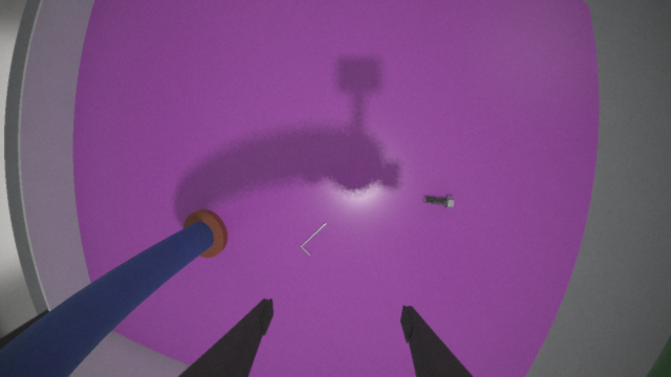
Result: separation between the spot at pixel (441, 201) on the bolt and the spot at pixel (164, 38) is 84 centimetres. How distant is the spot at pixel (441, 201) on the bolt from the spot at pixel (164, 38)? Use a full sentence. The direct distance between the spot at pixel (441, 201) on the bolt and the spot at pixel (164, 38) works out to 84 centimetres.
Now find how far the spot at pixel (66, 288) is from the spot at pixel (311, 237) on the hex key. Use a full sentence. Between the spot at pixel (311, 237) on the hex key and the spot at pixel (66, 288), the distance is 98.2 centimetres.
